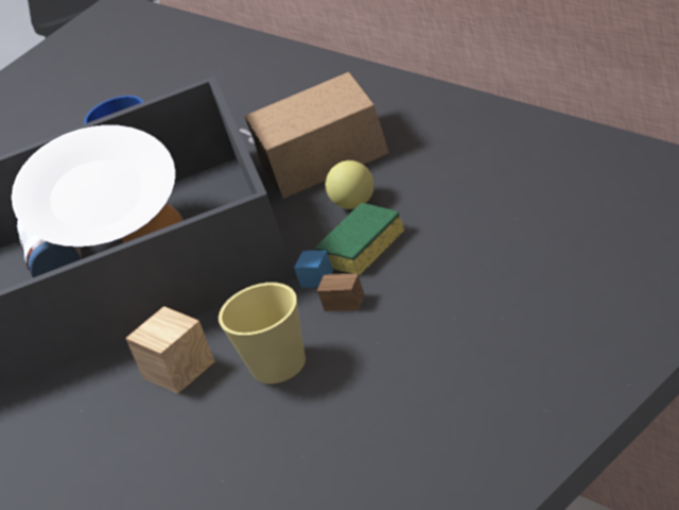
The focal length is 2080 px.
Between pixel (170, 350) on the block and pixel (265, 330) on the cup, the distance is 13 centimeters.
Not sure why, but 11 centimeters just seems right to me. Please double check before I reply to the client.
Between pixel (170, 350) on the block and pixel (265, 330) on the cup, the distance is 13 centimeters.
